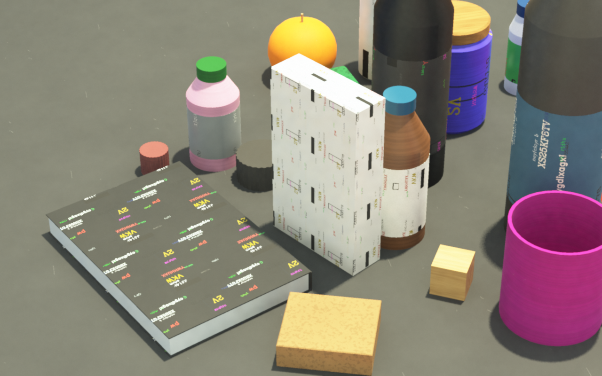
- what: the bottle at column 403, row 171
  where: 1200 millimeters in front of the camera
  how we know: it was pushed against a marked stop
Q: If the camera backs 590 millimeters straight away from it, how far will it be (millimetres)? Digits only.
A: 1790
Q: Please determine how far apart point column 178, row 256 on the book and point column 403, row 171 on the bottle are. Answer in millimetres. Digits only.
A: 212
